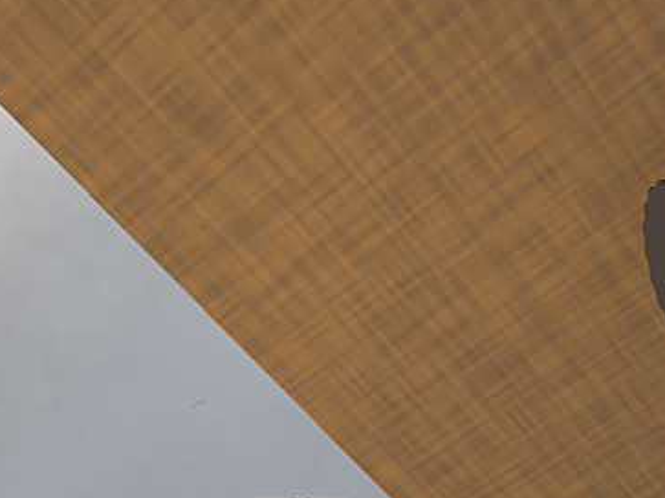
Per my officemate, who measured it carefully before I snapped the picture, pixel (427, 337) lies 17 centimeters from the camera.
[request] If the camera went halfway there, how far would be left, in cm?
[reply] 8.5 centimetres
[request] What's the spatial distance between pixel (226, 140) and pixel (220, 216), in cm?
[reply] 1.6 centimetres
